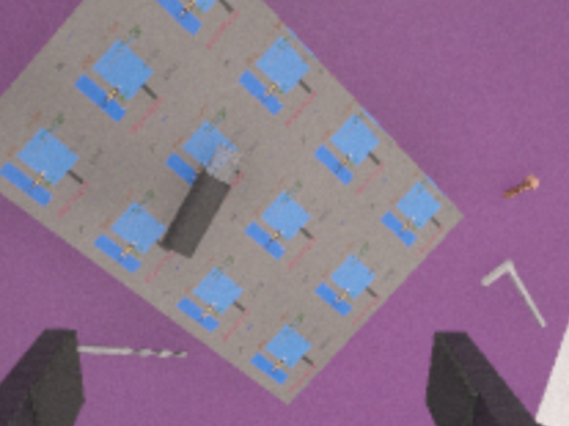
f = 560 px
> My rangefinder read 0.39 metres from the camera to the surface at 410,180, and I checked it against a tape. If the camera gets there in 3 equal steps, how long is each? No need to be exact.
0.13 metres
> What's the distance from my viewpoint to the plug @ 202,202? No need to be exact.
approximately 0.34 metres
